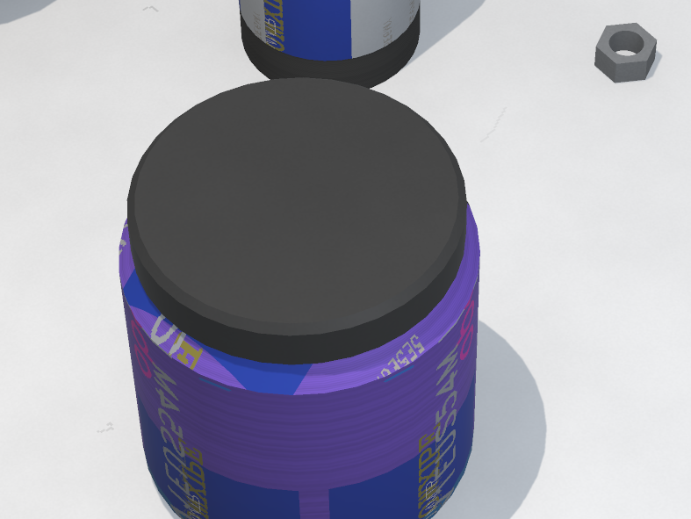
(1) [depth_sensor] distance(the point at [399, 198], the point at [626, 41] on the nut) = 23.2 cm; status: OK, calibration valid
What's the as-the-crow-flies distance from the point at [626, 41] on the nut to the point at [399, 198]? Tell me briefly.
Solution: No need to estimate: it's 23.2 cm.
